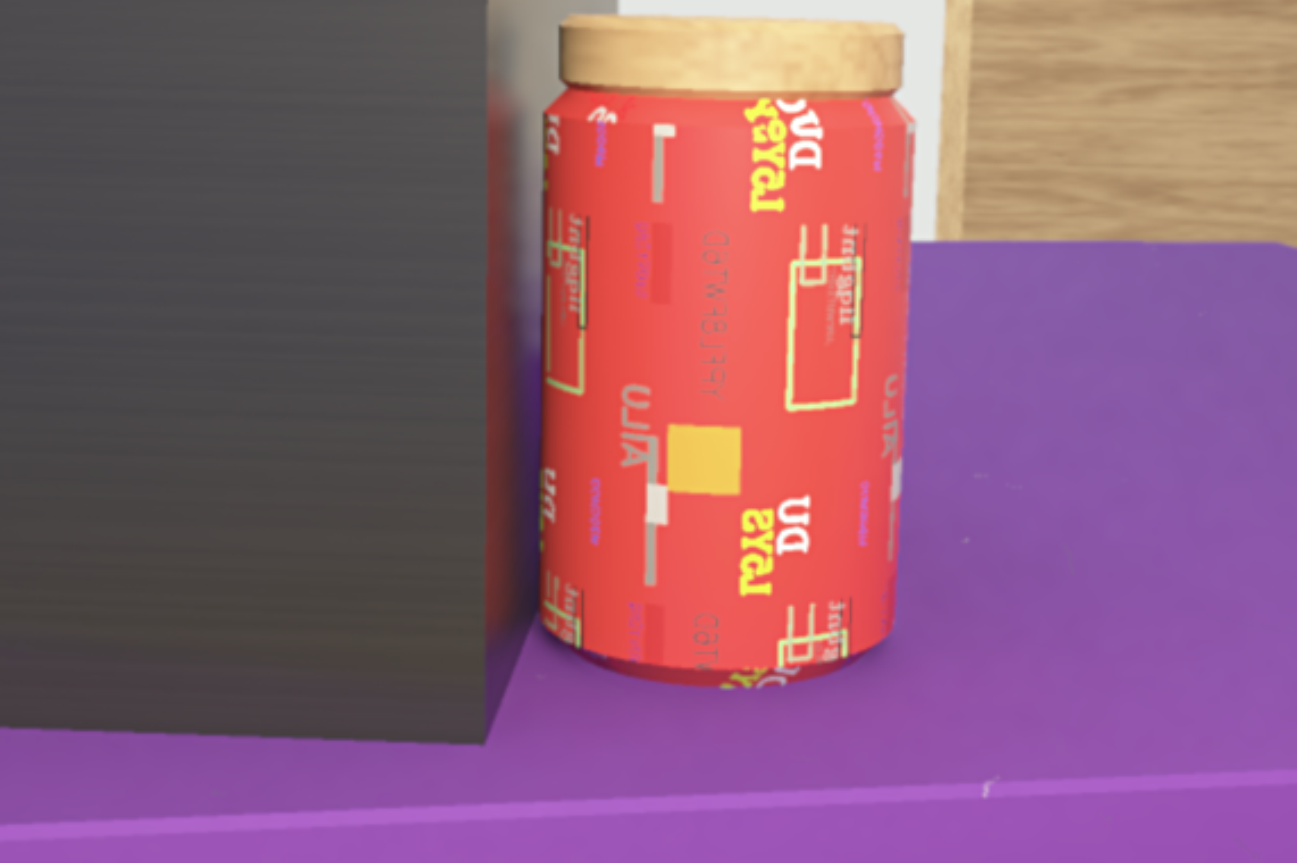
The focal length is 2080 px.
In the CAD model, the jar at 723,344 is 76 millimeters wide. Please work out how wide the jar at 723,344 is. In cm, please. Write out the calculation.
True span = 7.6 cm (from the question)
No estimate is needed, so the answer is 7.6 cm.
